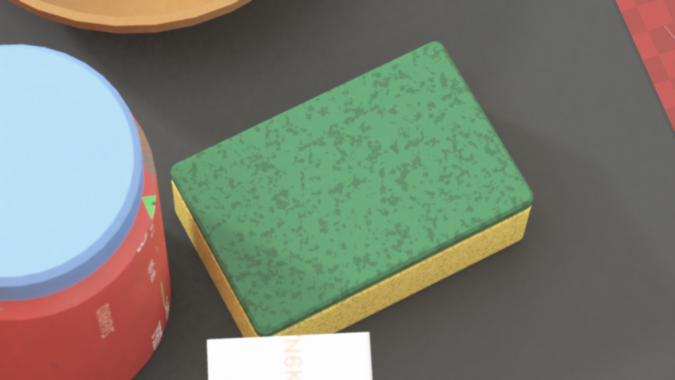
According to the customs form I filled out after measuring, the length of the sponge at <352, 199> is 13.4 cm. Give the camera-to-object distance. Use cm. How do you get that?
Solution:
Physical size = 13.4 cm, as given
Edge pixels: (208, 271), (493, 129)
Size in the image = √((493 - 208)² + (271 - 129)²) = 318 px
Focal length ≈ 2290 px
Depth = focal length · physical size / size in the image = 2290 · 13.4 / 318 = 96.5 cm
